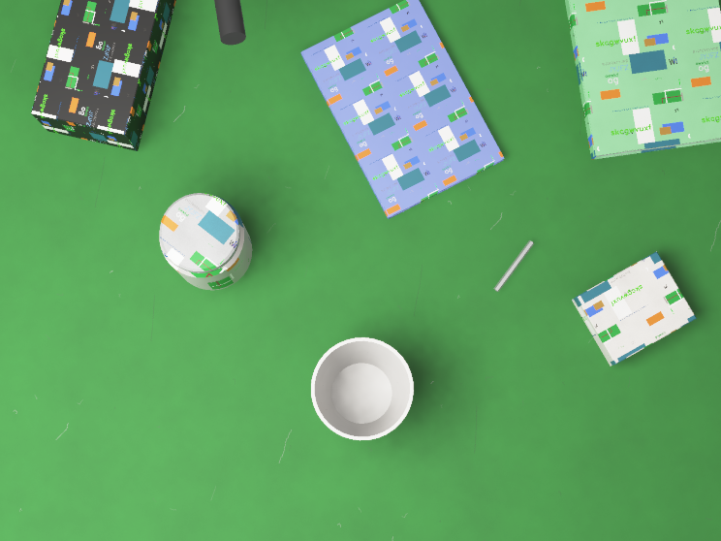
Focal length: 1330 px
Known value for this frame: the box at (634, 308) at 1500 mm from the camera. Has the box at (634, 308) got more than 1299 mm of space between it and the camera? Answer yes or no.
Yes
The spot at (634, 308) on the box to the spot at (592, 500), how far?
223 mm
